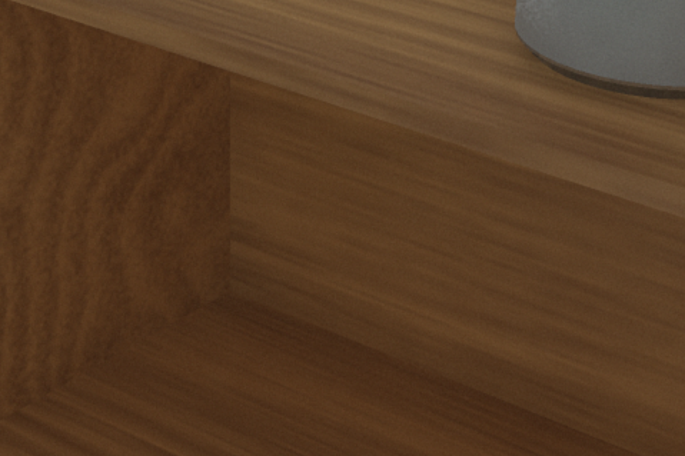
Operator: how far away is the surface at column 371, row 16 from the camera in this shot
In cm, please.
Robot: 52.7
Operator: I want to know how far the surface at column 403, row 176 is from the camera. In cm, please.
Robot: 72.7
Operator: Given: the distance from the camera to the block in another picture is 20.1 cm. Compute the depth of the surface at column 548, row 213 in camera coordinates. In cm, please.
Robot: 69.3
